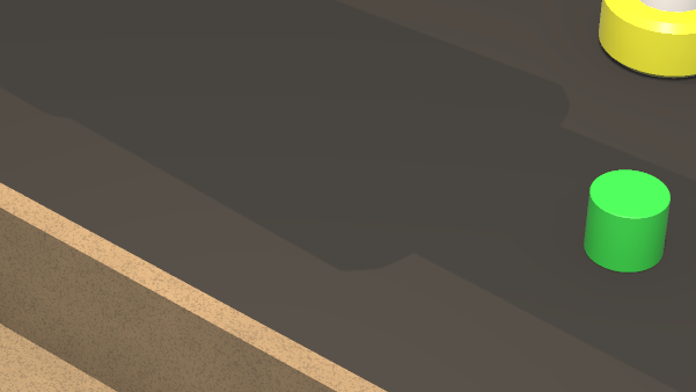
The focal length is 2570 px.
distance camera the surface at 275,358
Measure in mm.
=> I'd say 1090mm.
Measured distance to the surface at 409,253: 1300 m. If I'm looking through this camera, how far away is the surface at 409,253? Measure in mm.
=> I think there's been a mix-up: it looks like 1269mm, not 1300 m.
